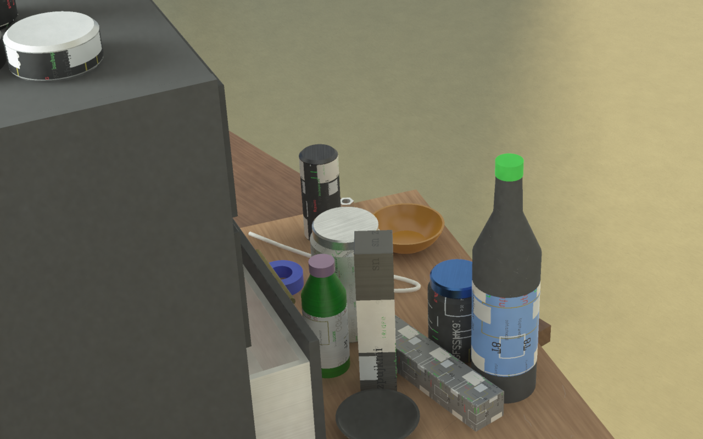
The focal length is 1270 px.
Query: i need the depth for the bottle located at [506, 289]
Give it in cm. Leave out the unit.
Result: 138.2
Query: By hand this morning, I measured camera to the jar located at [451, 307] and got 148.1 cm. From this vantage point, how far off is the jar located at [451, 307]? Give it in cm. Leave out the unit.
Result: 148.1
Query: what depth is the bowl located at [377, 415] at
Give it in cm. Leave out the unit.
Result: 145.3
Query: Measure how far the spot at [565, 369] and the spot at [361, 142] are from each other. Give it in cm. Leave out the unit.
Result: 110.1
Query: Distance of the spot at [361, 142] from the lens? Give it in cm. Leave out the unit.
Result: 353.5
